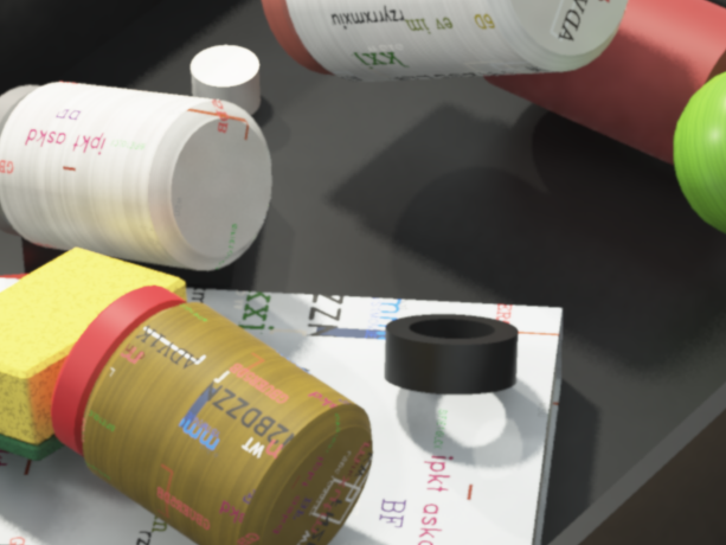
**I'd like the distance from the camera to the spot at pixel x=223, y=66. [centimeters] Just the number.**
193

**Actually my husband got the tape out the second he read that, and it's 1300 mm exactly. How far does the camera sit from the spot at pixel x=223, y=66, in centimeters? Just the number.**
130

